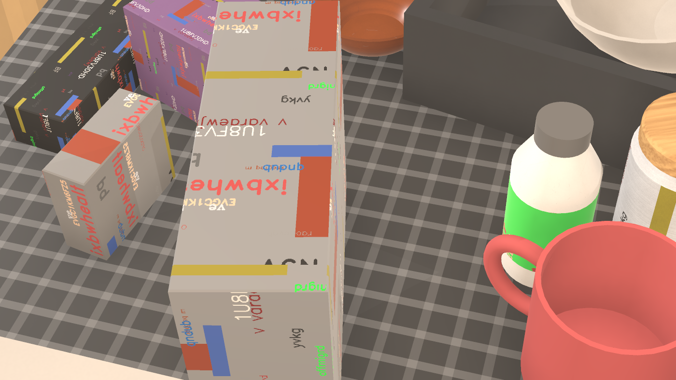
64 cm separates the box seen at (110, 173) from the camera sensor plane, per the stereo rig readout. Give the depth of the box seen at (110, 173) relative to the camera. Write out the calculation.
Distance = 64.0 cm (from the question)
Answer: 64.0 cm
